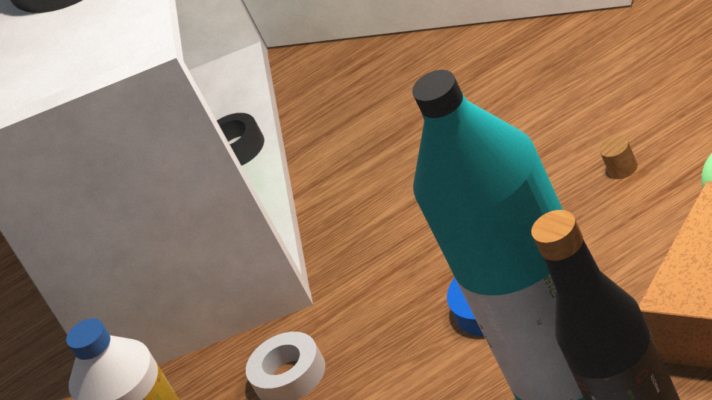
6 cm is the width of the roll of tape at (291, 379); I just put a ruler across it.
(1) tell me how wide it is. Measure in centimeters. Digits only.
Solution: 6
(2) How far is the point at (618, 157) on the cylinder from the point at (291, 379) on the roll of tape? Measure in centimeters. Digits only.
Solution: 32
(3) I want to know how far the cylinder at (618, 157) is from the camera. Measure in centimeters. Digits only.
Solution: 216
